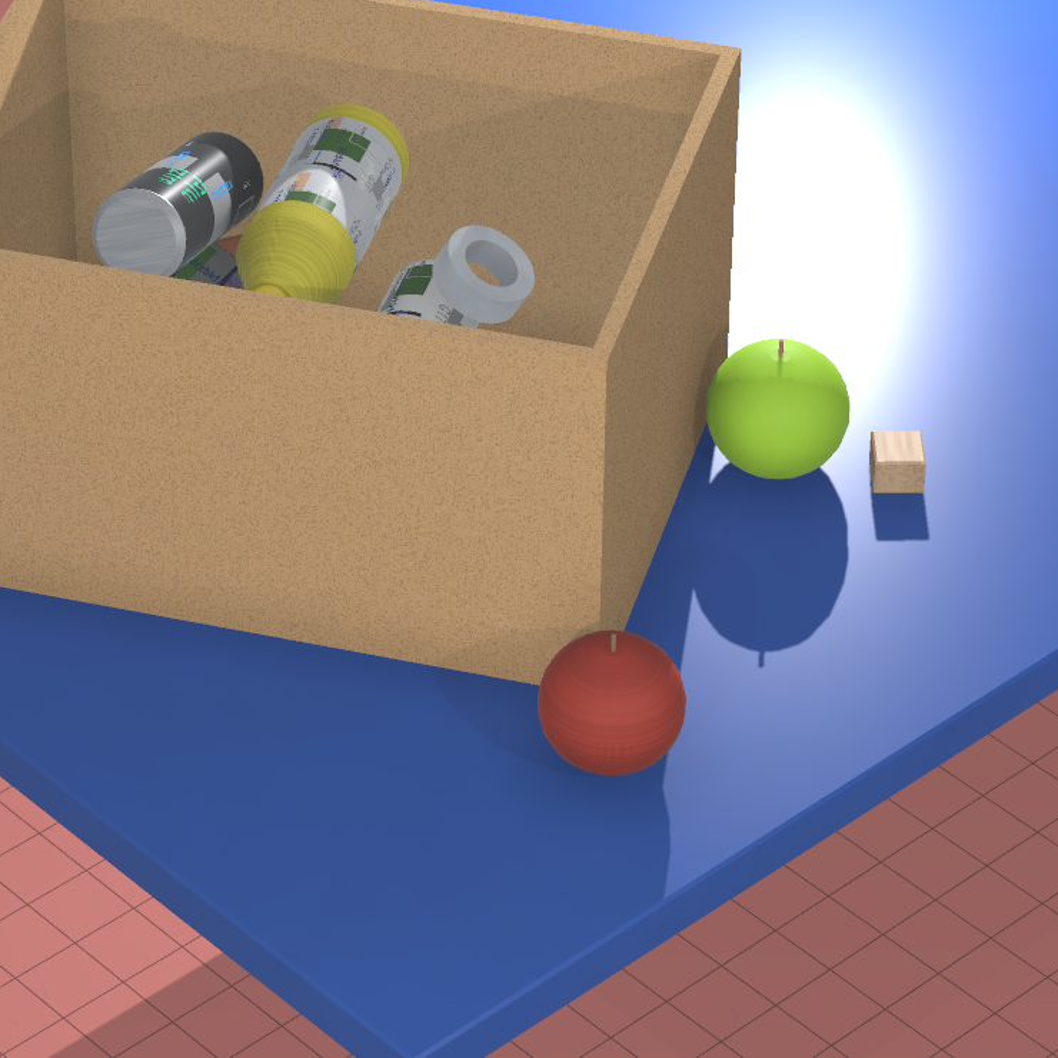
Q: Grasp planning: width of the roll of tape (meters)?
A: About 0.05 m across.
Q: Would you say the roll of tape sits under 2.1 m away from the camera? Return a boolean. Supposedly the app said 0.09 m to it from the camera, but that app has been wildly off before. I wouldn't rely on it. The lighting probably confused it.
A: false
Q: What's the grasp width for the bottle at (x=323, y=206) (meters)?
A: My estimate is 0.06 m.
